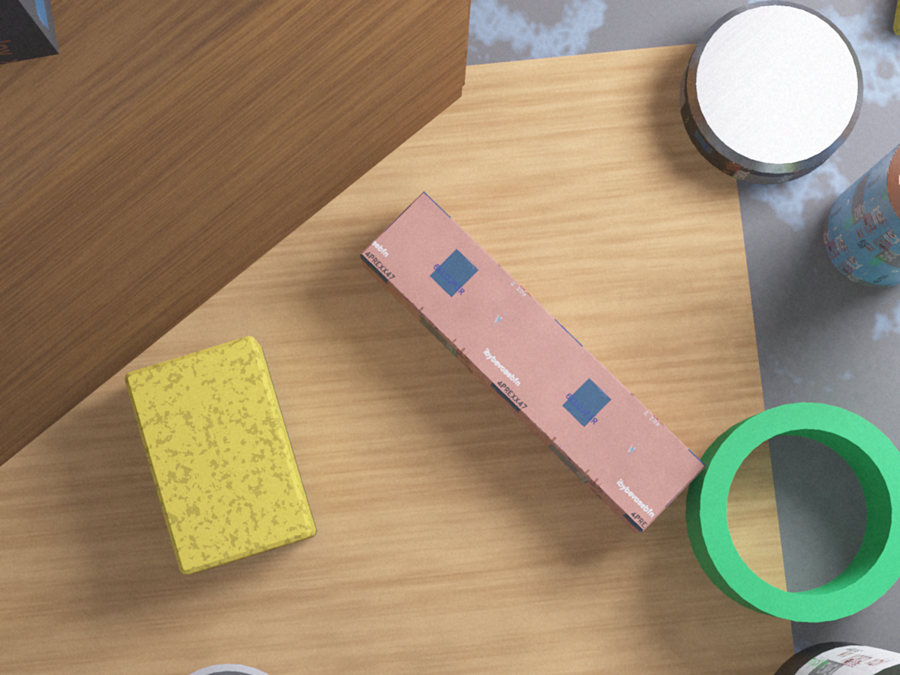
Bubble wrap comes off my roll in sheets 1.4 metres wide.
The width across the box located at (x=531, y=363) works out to 0.045 metres.
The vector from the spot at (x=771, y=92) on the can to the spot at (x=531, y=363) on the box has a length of 0.174 metres.
